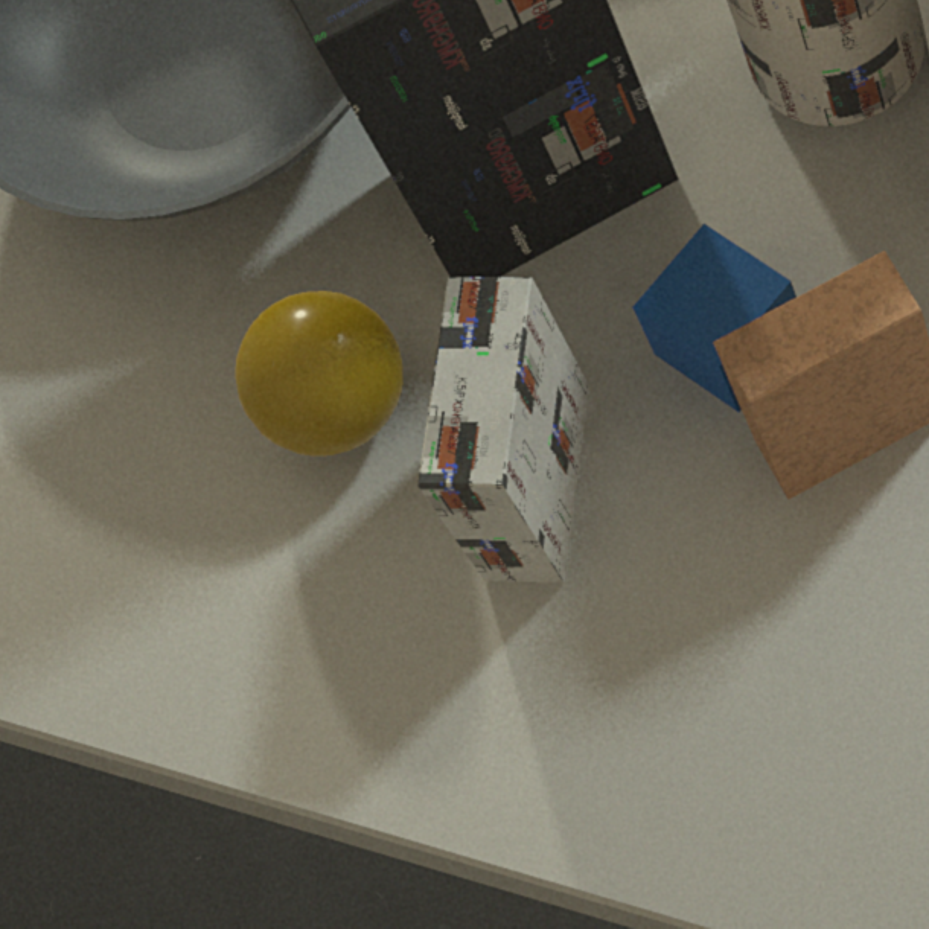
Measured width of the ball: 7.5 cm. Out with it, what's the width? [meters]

0.075

